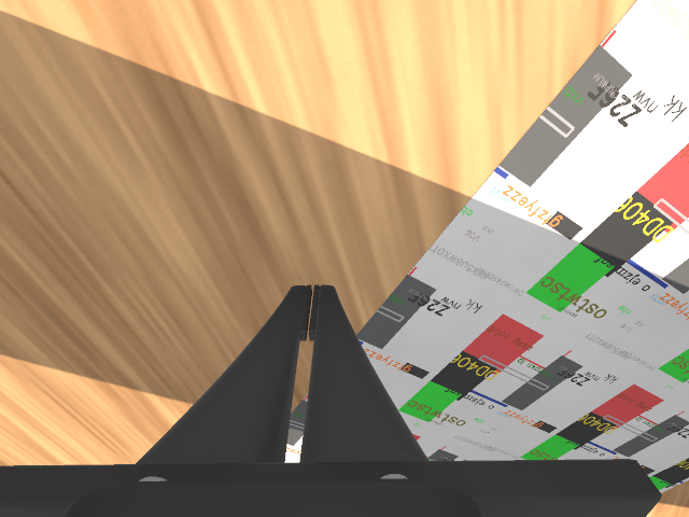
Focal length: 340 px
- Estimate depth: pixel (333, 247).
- 10.8 centimetres
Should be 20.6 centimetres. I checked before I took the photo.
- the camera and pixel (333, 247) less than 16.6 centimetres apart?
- No
